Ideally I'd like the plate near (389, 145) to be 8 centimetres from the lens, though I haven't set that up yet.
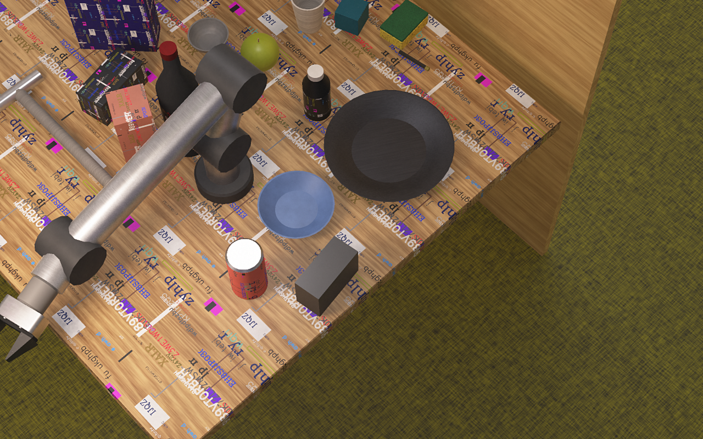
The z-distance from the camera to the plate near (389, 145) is 238 centimetres.
